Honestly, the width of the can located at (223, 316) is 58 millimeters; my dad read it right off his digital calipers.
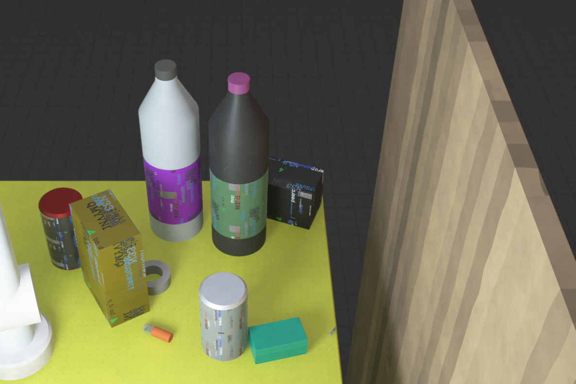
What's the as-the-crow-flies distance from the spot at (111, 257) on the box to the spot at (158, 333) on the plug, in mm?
Straight line: 133 millimeters.
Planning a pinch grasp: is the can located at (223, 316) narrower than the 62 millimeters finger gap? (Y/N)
Y
